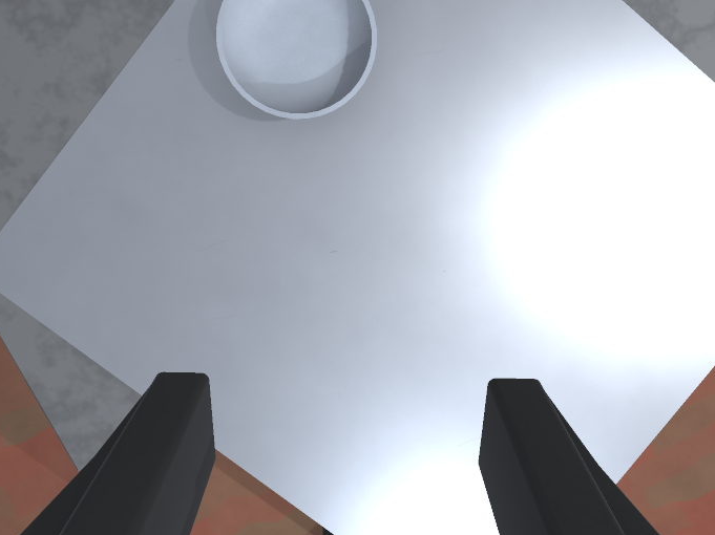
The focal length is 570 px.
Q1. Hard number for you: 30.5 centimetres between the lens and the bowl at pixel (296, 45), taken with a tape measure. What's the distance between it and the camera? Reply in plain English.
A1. The camera is separated from the bowl at pixel (296, 45) by 30.5 centimetres.

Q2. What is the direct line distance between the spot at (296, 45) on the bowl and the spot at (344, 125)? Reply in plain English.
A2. The distance from the spot at (296, 45) on the bowl to the spot at (344, 125) is 4.9 centimetres.

